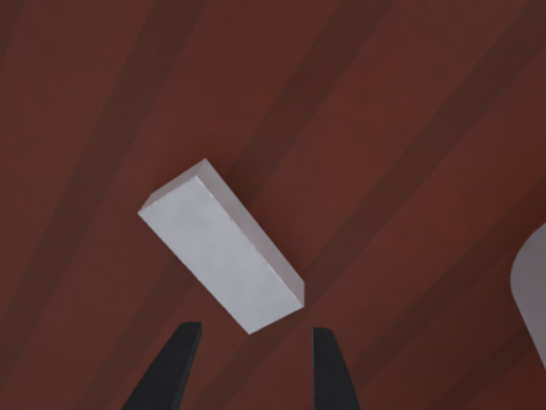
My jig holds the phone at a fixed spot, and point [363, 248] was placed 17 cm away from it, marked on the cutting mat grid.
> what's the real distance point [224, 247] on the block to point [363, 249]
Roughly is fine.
About 5 cm
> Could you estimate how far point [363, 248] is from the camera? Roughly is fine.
17 cm
